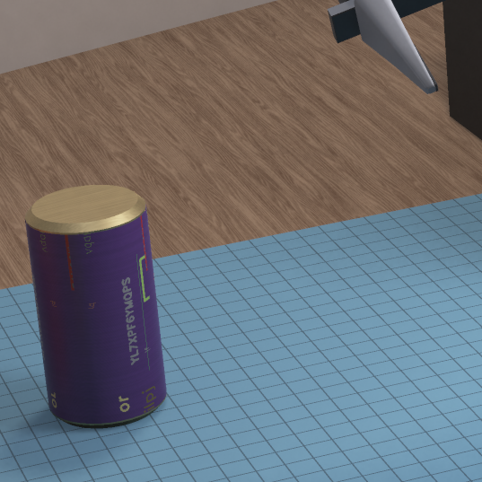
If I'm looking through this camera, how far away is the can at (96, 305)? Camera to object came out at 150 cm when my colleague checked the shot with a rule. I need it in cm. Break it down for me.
Distance = 150.0 cm (your figure)
So the depth is 150.0 cm.
